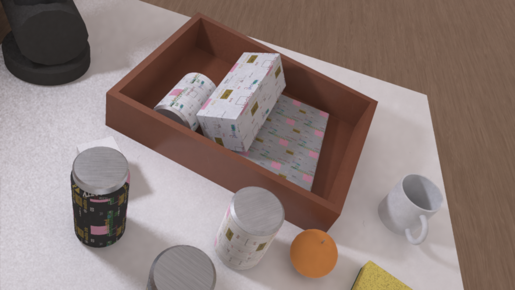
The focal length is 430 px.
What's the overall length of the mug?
11 centimeters.
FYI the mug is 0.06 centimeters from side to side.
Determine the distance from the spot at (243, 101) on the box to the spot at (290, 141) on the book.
13 centimeters.
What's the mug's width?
I think there's been a mix-up: it looks like 7 centimeters, not 0.06 centimeters.
